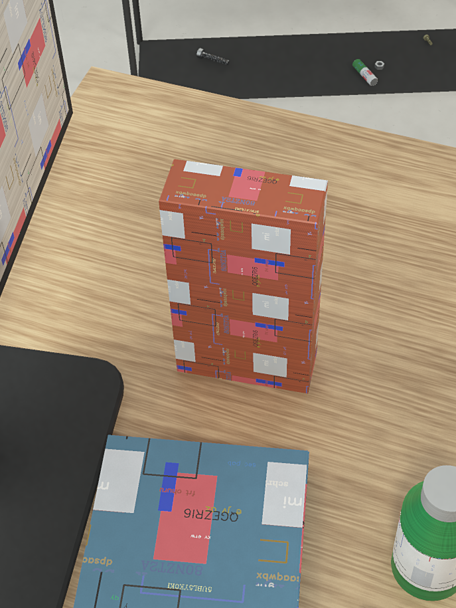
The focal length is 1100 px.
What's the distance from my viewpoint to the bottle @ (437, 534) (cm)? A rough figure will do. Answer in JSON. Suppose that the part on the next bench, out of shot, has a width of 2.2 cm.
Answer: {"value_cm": 64}
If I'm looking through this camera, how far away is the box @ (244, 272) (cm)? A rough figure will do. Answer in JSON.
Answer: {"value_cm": 71}
